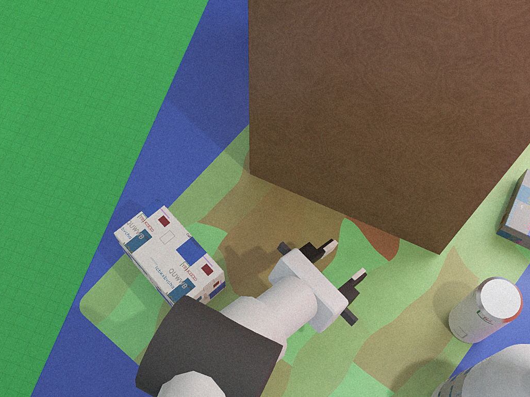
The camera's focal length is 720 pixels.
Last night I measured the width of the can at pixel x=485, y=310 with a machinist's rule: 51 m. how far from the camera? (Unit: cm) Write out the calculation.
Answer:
51 m can't be right, so I'll go by the picture.
True size ≈ 5.1 cm
Opposite edges: (472, 291), (497, 329)
Size in pixels = √((497 − 472)² + (329 − 291)²) = 45 px
Depth = focal length × true size / size in pixels = 720 × 5.1 / 45 = 81.6 cm
